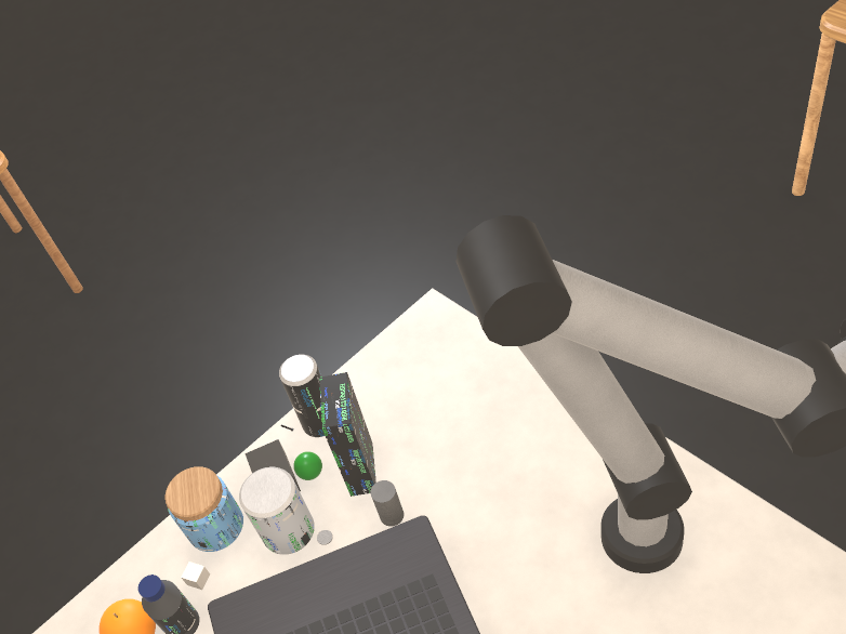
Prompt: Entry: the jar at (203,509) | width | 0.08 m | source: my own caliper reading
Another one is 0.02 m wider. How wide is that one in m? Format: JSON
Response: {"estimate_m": 0.1}

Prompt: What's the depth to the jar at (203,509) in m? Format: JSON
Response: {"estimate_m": 1.28}

